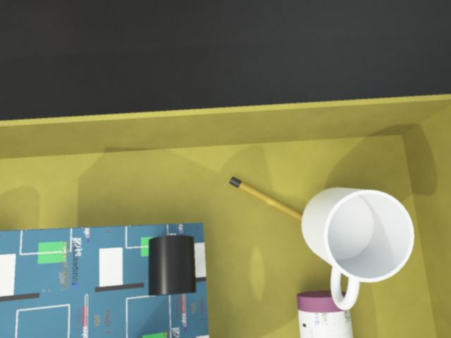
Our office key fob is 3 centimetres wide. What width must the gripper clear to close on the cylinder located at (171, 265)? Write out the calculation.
Distance ≈ 33.3 cm
Endpoints: (148, 265), (194, 265)
Size in the image = 194 − 148 = 46 px
Focal length ≈ 360 px
Actual size = distance × size in the image / focal length = 33.3 × 46 / 360 = 4.3 cm
